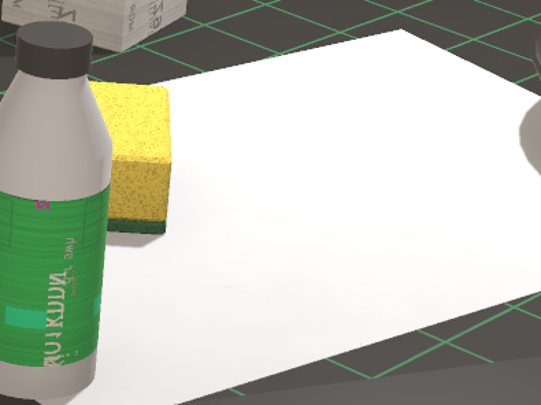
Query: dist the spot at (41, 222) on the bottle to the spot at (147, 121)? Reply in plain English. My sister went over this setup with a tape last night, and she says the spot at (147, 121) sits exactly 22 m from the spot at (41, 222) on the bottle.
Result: That 22 m doesn't fit this picture. I'd estimate 22.1 centimeters.
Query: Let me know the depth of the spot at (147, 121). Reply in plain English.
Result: Somewhere near 139.7 centimeters.
